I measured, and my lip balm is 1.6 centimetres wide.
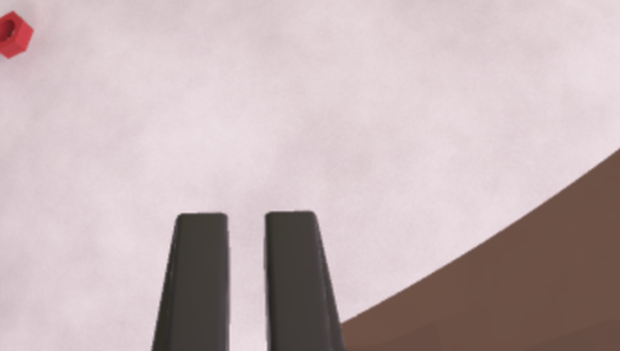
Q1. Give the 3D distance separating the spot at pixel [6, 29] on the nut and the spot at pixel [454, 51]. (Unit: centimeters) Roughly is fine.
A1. 21

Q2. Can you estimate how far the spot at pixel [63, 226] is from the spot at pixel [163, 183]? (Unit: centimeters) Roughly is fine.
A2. 5

